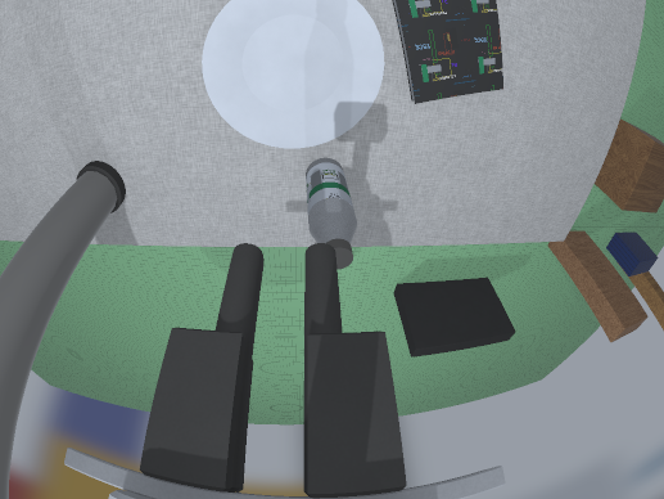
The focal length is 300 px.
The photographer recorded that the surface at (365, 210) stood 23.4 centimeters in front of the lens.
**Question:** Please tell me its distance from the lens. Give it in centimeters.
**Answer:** 23.4

